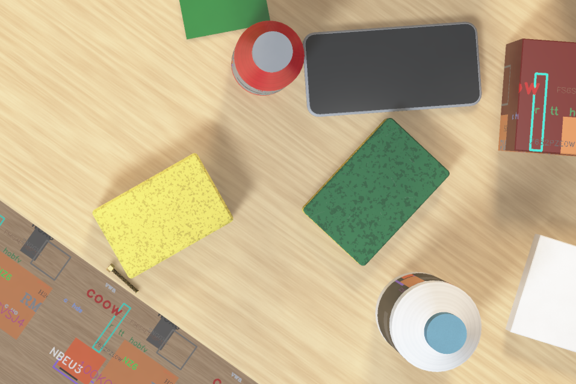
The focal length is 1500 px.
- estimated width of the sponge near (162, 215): 6.4 cm
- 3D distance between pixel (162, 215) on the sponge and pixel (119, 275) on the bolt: 7.2 cm
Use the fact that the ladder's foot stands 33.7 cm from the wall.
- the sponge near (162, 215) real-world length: 9.8 cm
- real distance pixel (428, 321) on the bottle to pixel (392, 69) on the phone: 23.8 cm
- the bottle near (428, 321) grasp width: 6.8 cm
